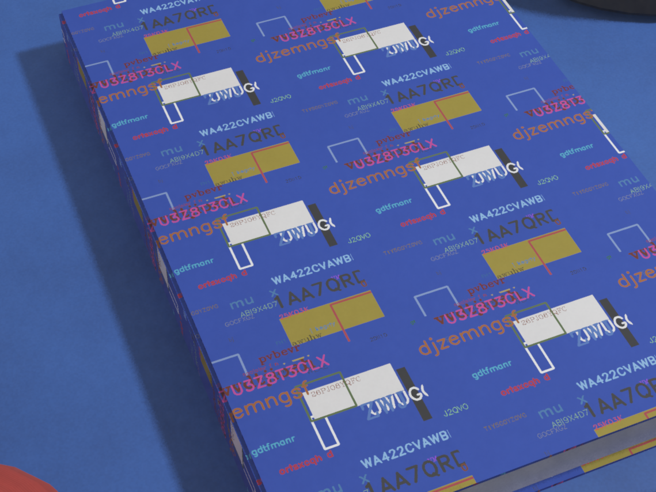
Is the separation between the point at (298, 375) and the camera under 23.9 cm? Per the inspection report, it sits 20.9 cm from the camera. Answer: yes
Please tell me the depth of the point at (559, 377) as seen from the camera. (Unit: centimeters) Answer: 21 cm.
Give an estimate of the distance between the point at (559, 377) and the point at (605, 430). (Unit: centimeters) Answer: I get 1.2 cm.
